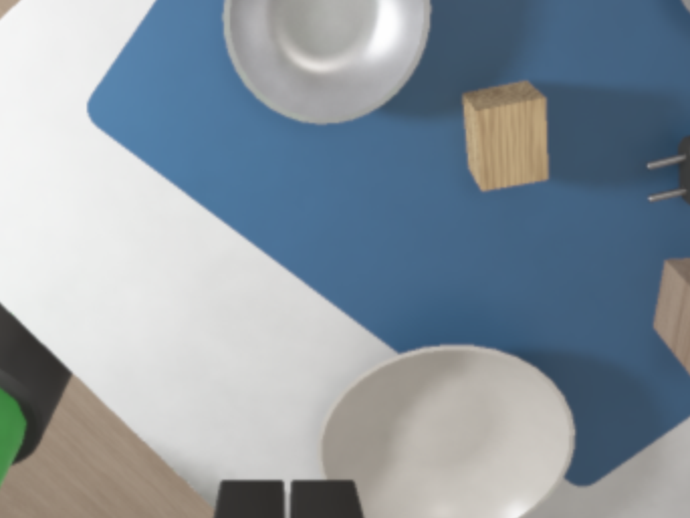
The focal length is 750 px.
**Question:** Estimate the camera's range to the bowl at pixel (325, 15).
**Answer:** 38 cm

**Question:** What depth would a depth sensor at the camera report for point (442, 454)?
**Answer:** 50.6 cm

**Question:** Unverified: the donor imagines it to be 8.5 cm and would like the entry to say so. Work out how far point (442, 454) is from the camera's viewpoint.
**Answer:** 50.6 cm

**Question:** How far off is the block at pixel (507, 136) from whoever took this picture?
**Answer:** 38 cm

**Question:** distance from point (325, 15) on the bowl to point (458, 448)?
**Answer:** 29 cm

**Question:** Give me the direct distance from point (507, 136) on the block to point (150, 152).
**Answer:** 18.8 cm

